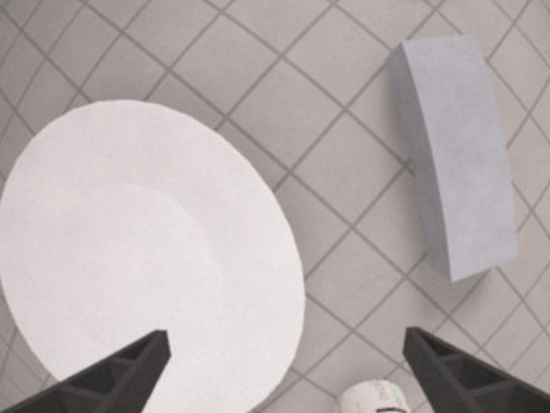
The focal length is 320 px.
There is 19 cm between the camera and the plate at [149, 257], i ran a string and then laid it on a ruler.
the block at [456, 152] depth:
14.6 cm
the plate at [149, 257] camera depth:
19 cm
